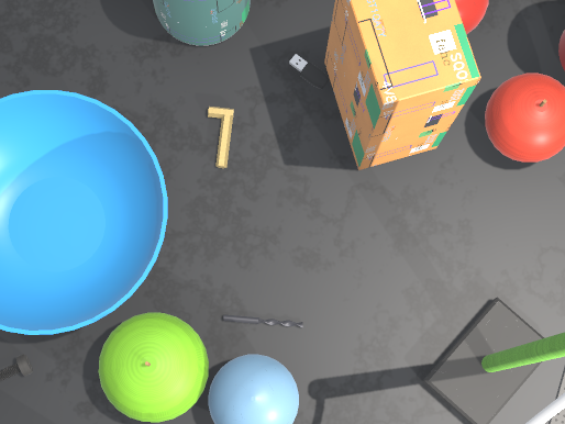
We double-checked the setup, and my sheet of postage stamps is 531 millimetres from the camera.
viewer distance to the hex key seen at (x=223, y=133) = 772 millimetres
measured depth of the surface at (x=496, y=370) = 710 millimetres
